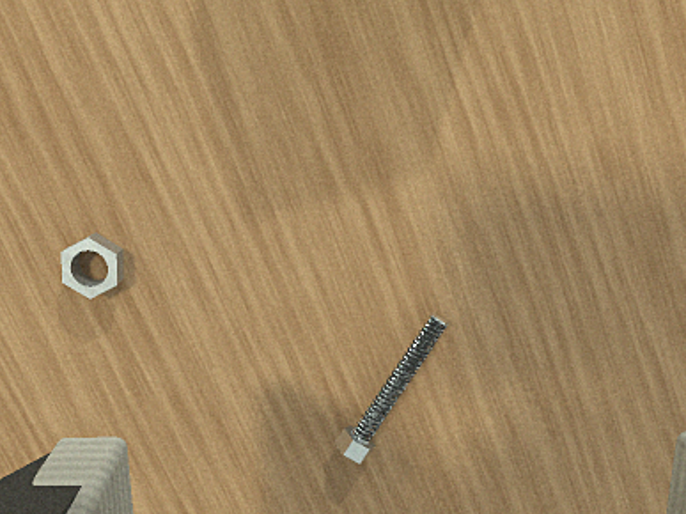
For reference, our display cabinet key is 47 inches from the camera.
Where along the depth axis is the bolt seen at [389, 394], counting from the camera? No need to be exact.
I'd estimate 5 inches.
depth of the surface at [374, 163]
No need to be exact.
I'd estimate 5 inches.
